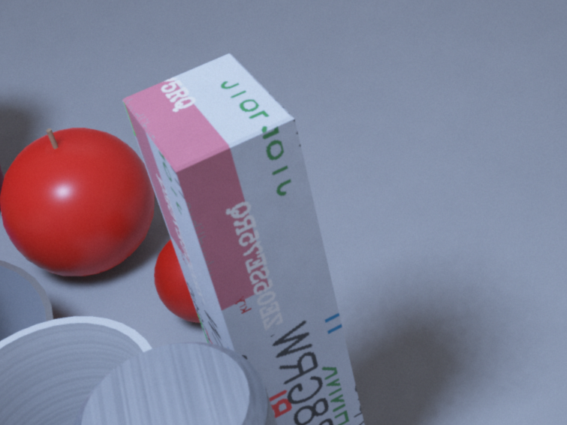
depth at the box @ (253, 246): 12.3 inches
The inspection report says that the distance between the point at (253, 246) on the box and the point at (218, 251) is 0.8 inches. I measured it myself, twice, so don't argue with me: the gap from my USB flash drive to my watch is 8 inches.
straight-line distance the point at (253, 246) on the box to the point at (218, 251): 0.8 inches
